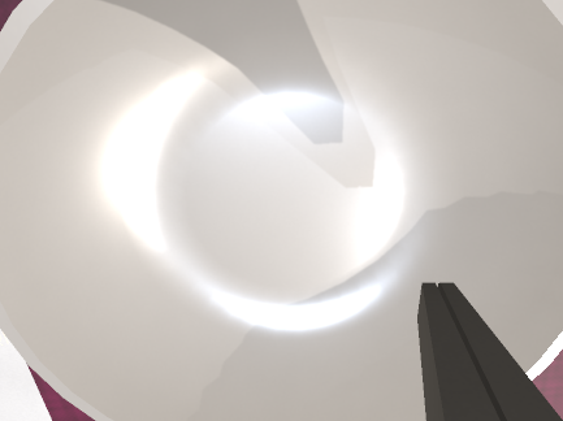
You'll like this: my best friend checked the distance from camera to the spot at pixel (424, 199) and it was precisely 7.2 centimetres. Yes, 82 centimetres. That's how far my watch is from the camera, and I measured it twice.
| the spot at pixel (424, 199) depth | 7.2 centimetres |
